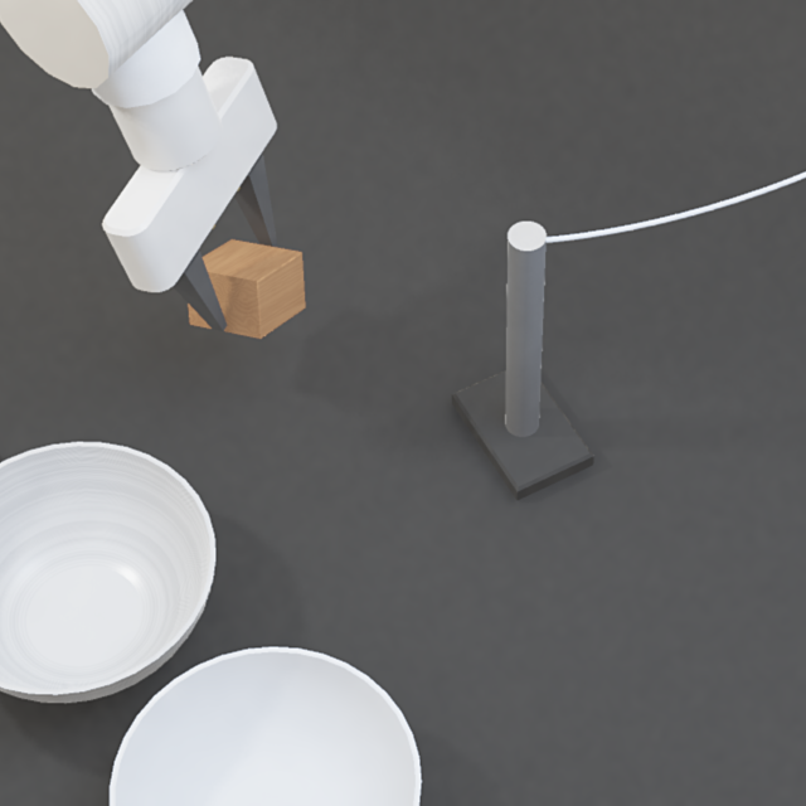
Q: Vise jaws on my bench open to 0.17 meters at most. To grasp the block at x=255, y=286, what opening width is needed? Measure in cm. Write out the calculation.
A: Depth ≈ 134.4 cm
Edge pixels: (218, 297), (303, 271)
Apparent span = sqrt((303 - 218)^2 + (297 - 271)^2) = 89 px
Focal length ≈ 2040 px
True span = depth * apparent span / focal length = 134.4 * 89 / 2040 = 5.9 cm
